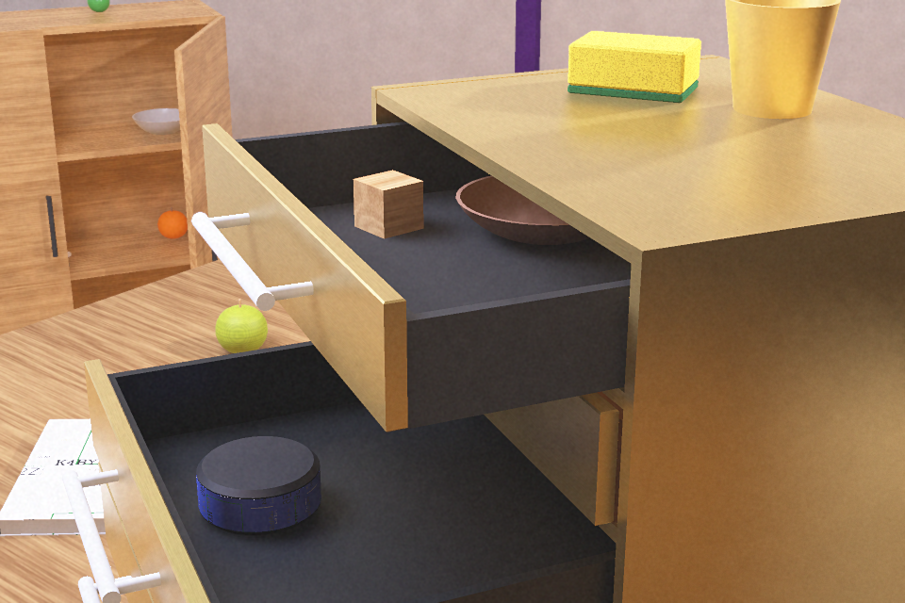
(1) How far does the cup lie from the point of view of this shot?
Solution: ~92.8 centimetres
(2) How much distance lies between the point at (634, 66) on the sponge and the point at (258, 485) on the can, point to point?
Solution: ~40.7 centimetres
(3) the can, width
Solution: ~8.2 centimetres
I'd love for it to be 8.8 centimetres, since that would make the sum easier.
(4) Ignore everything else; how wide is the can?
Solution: ~8.2 centimetres
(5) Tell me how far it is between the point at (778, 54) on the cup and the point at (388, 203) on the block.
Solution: ~28.8 centimetres
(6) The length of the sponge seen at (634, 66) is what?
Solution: ~9.8 centimetres
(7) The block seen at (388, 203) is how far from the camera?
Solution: ~95.6 centimetres
